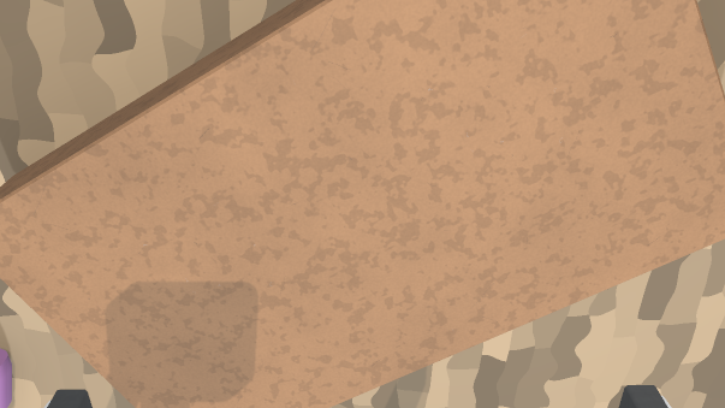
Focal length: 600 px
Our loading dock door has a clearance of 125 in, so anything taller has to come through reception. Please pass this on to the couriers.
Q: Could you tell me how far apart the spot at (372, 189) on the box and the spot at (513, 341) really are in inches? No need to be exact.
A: Straight line: 4 in.
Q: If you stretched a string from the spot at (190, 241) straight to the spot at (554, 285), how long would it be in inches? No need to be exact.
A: Around 4 in.
